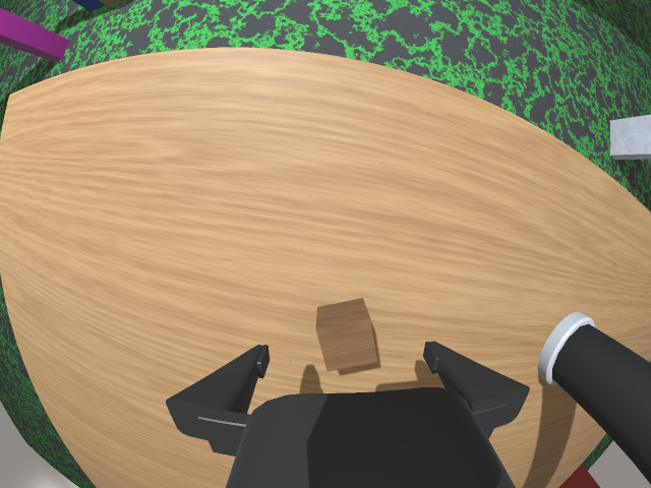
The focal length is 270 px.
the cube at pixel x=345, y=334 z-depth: 162 millimeters
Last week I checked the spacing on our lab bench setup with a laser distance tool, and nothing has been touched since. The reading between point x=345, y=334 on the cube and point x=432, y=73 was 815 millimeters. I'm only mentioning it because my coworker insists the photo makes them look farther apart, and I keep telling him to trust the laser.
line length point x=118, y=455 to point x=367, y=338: 461 millimeters
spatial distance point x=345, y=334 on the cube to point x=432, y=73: 815 millimeters
